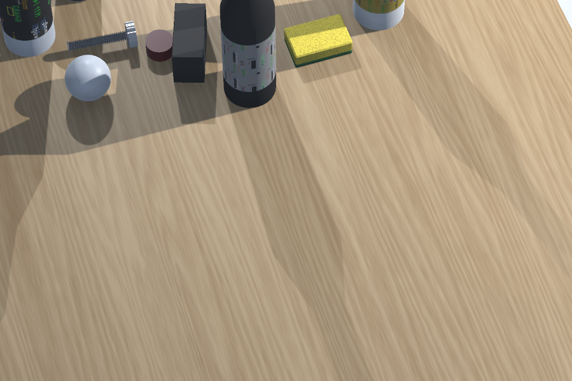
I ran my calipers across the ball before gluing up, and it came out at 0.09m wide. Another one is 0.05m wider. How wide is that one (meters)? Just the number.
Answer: 0.14
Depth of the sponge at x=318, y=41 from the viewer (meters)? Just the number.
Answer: 4.13
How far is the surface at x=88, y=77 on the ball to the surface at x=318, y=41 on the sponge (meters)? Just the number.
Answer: 0.47
